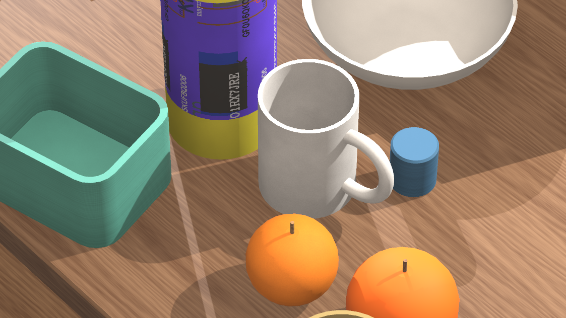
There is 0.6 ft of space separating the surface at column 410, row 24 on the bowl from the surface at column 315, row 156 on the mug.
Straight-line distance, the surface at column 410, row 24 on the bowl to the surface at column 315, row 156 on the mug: 0.6 ft.
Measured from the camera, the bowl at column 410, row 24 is 4.9 ft away.
